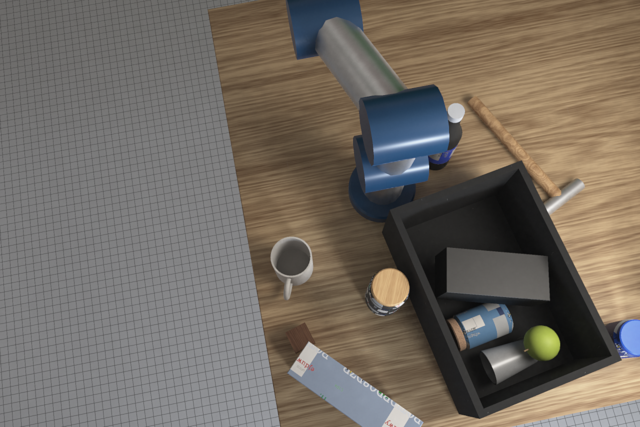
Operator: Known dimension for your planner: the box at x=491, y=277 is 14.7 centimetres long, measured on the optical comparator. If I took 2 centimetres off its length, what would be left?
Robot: 12.7 centimetres
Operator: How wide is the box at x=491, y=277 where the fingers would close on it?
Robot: Approximately 7 centimetres
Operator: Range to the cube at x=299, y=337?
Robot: Approximately 87 centimetres
